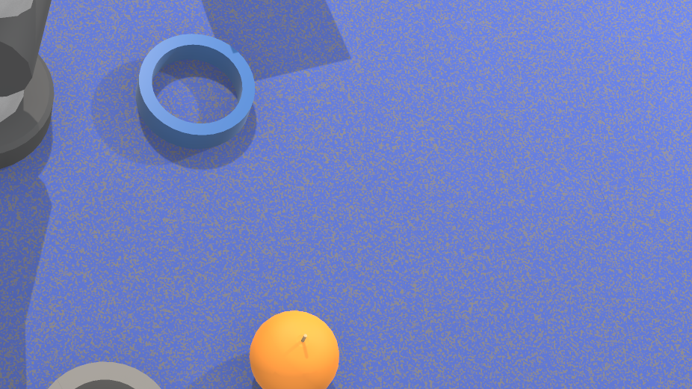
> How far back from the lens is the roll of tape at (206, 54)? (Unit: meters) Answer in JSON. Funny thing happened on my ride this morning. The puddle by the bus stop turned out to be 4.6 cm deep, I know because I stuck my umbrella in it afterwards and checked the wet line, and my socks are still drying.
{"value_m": 1.37}
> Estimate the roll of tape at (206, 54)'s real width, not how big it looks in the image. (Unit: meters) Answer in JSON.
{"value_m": 0.1}
